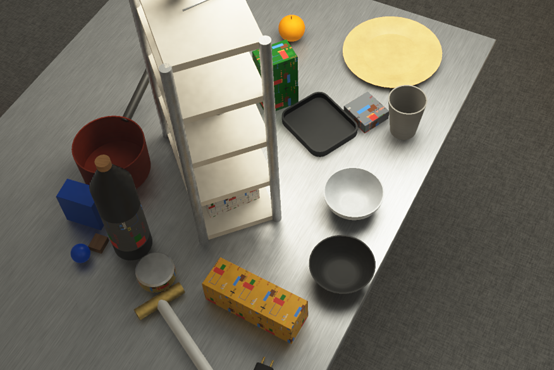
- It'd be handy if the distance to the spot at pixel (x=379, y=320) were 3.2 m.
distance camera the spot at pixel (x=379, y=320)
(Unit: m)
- 2.5 m
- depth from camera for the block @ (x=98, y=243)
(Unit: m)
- 1.7 m
